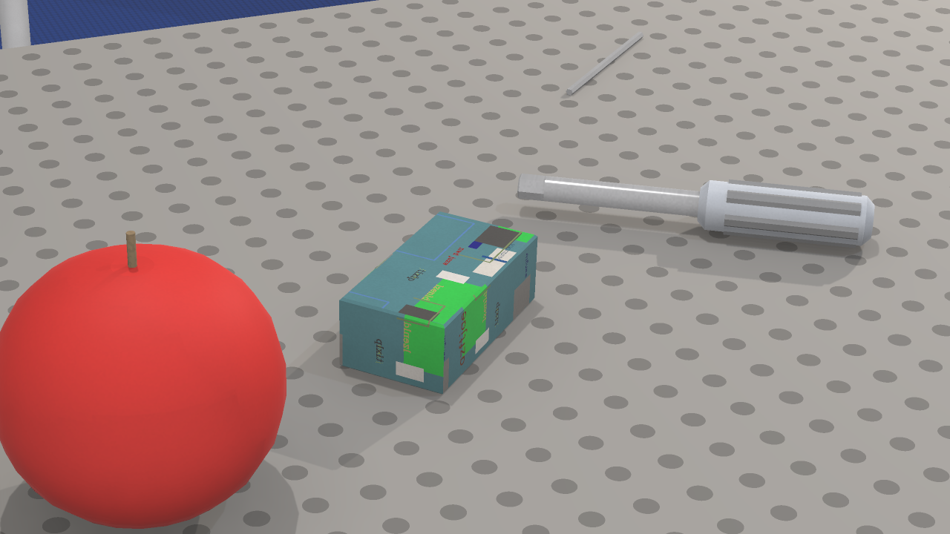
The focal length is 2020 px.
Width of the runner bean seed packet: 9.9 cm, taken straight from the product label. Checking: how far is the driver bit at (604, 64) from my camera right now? 87.8 cm.
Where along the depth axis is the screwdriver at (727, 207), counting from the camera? 73.3 cm.
